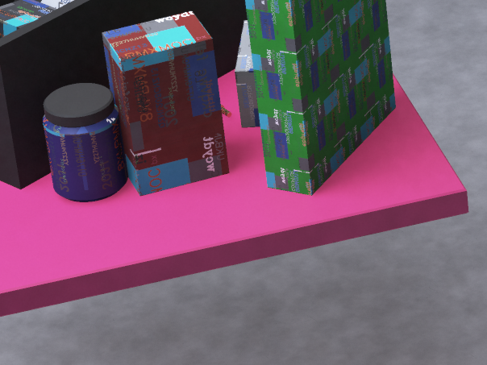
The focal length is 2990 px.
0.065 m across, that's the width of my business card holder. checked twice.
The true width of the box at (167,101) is 0.1 m.
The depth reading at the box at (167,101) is 3.09 m.
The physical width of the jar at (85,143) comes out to 0.08 m.
